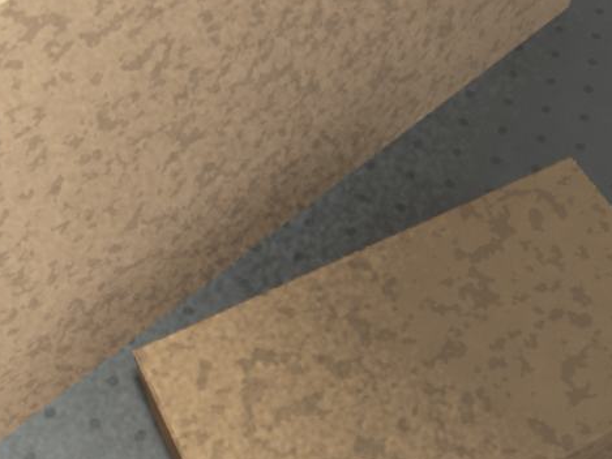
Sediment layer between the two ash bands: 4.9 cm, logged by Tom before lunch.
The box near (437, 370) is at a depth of 21 cm.
